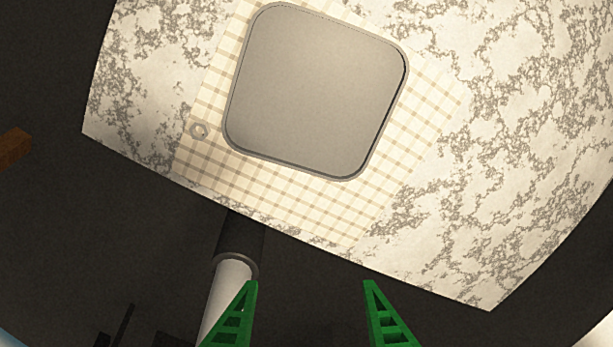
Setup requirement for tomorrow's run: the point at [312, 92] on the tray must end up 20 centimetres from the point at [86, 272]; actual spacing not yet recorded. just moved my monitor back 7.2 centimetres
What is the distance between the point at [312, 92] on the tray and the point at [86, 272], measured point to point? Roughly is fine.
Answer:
195 centimetres.
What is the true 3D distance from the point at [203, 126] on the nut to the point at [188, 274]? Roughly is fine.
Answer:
135 centimetres.
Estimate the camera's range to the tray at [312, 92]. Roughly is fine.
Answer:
39 centimetres.
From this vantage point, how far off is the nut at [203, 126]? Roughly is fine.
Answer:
40 centimetres.
